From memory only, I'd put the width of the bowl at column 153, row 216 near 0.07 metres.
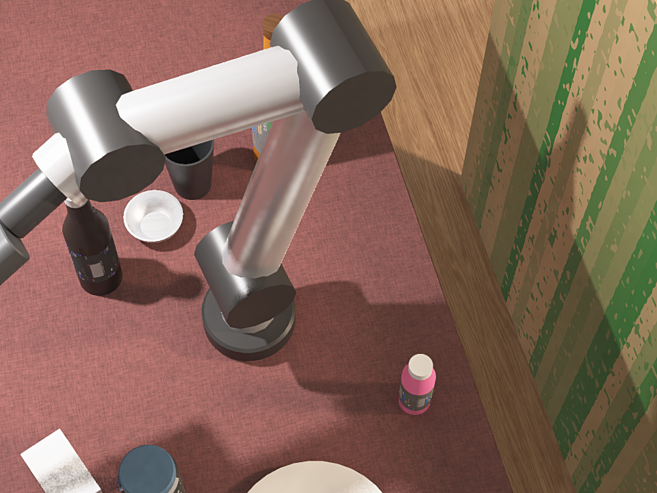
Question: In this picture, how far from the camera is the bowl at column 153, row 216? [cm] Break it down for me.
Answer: Real size ≈ 8.1 cm
Opposite edges: (124, 216), (182, 216)
Size in the image = 182 - 124 = 58 px
Focal length ≈ 1290 px
Depth = focal length · real size / size in the image = 1290 · 8.1 / 58 = 180.2 cm
